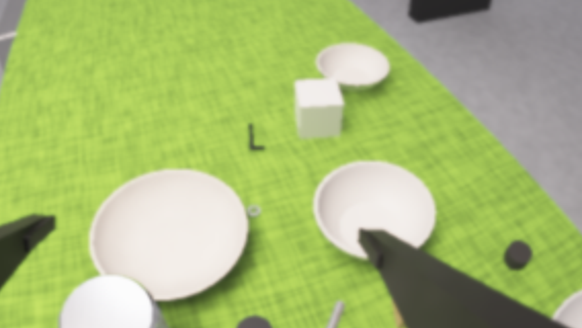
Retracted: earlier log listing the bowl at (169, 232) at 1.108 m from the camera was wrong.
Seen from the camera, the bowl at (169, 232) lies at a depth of 0.459 m.
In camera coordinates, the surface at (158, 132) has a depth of 0.573 m.
